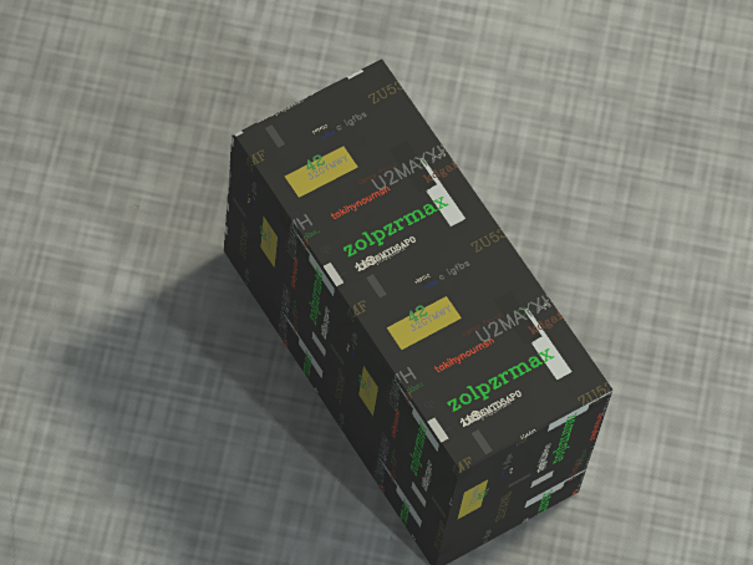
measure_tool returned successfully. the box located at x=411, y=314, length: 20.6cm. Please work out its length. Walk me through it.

True size ≈ 20.6 cm (given)
Answer: 20.6 cm
